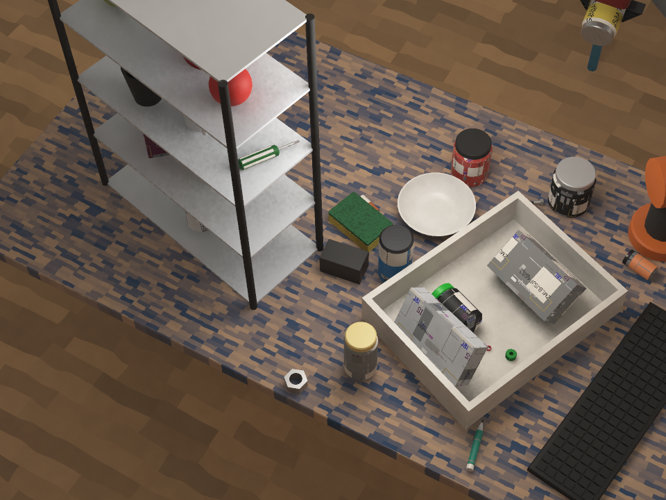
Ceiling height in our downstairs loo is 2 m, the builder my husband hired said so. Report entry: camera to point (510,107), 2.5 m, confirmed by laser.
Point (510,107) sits 2.5 m from the camera.
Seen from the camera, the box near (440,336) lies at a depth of 1.6 m.
